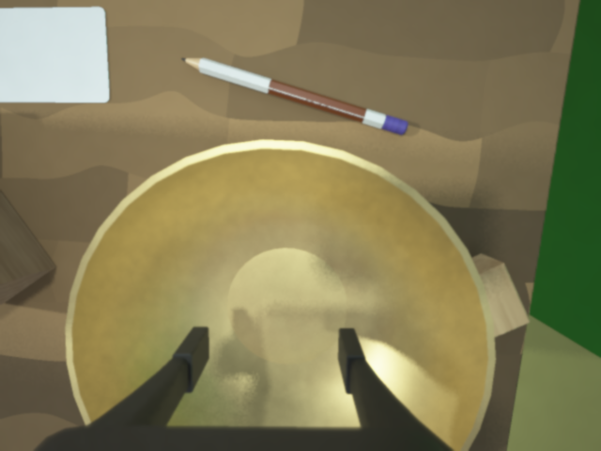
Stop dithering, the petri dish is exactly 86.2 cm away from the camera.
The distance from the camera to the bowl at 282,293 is 20.3 cm.
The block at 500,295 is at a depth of 17.4 cm.
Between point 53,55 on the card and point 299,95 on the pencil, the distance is 15.1 cm.
